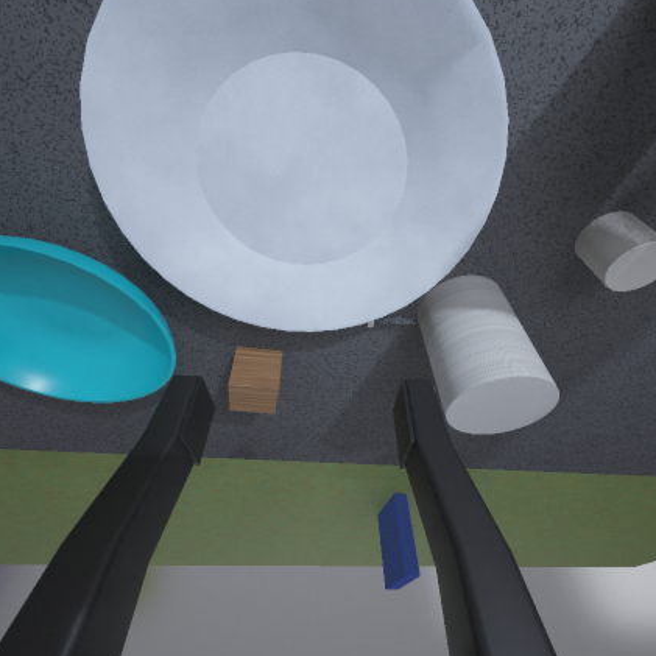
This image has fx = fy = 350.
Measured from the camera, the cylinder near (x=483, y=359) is 0.195 m away.
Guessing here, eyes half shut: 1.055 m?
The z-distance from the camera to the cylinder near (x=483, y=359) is 0.195 m.
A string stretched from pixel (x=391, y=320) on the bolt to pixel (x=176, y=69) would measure 0.193 m.
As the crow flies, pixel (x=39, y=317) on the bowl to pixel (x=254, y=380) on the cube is 0.164 m.
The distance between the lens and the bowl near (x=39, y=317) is 0.259 m.
